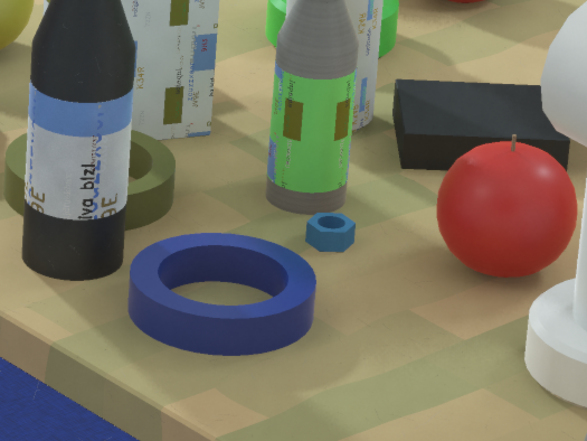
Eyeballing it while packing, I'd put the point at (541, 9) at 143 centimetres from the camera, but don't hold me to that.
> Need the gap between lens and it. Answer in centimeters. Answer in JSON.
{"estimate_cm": 299}
